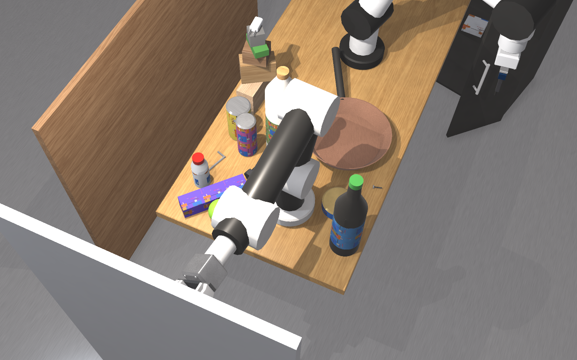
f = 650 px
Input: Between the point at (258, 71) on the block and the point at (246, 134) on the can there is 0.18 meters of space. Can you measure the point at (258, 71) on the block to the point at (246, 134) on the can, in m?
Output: 0.18 meters
